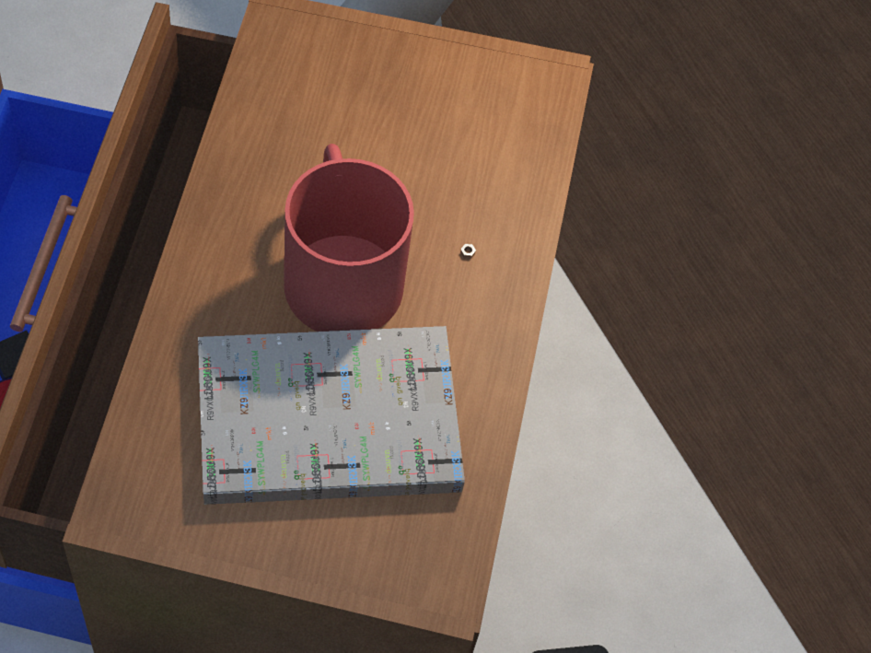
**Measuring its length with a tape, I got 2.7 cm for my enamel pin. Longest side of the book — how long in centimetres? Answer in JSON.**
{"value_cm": 17.9}

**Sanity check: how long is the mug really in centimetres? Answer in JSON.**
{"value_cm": 12.3}

